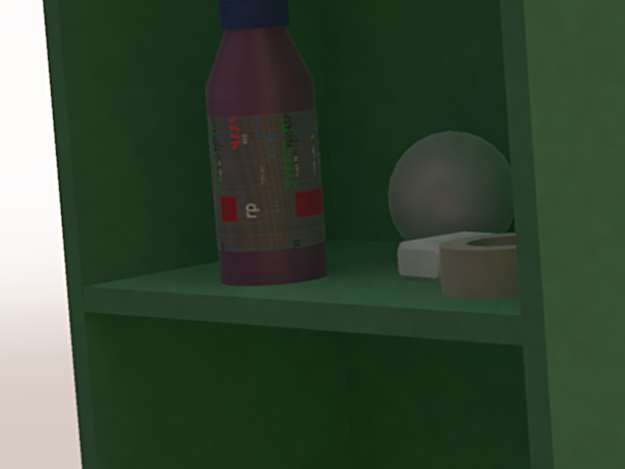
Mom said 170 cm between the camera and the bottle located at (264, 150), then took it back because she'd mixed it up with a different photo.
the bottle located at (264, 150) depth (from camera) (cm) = 107.6
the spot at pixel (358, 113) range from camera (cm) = 121.5
